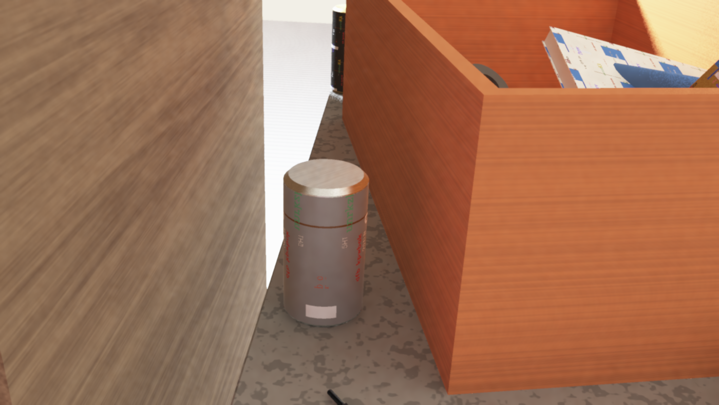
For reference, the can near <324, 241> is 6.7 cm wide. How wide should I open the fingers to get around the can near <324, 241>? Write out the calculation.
True size = 6.7 cm (from the question)
So the width is 6.7 cm.
